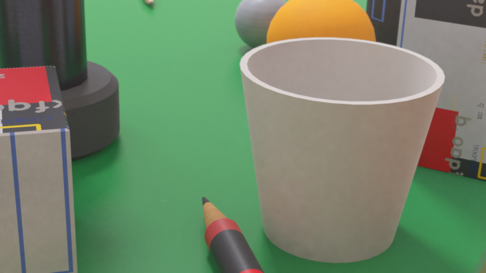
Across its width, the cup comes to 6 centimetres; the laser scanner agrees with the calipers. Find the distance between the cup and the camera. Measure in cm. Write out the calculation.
Real span = 6.0 cm (your figure)
Edges: (247, 119), (414, 172)
Span in pixels = sqrt((414 - 247)**2 + (172 - 119)**2) = 175 px
Focal length ~ 840 px
Distance = focal length * real span / span in pixels = 840 * 6.0 / 175 = 28.8 cm
